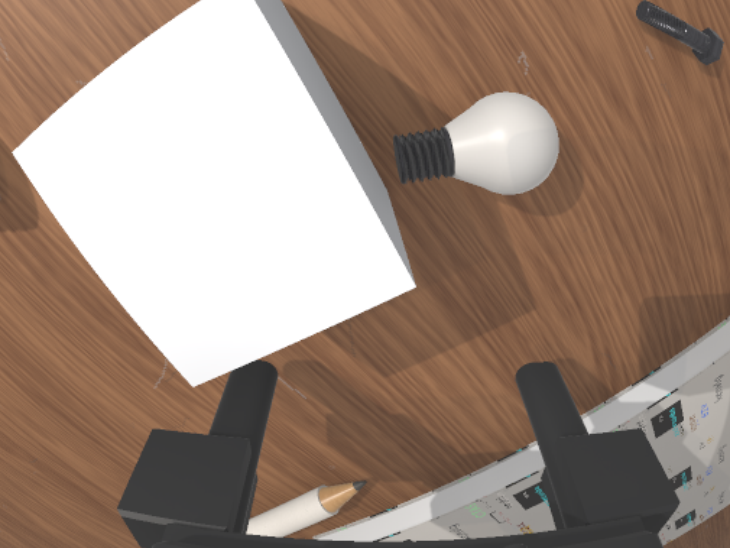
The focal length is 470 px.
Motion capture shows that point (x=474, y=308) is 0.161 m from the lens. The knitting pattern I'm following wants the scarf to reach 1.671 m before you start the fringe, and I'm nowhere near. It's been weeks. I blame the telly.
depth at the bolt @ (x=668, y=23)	0.107 m
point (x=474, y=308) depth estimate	0.161 m
